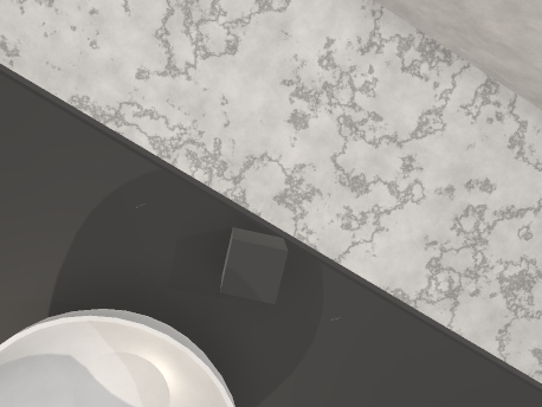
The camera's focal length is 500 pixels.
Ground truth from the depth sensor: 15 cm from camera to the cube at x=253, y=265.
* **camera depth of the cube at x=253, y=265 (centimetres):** 15
